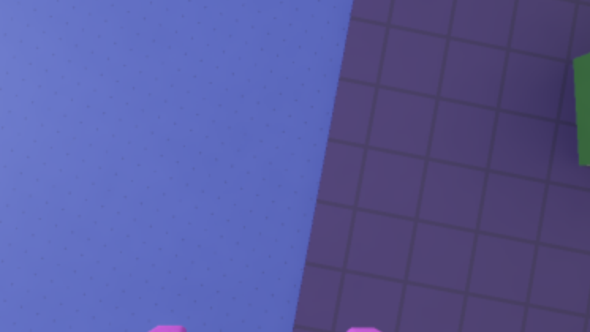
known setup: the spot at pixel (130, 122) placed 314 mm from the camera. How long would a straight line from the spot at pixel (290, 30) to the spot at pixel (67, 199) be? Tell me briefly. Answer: Straight line: 113 mm.
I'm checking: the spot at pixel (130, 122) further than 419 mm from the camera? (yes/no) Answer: No.
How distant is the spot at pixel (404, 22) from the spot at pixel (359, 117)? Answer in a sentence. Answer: I get 43 mm.
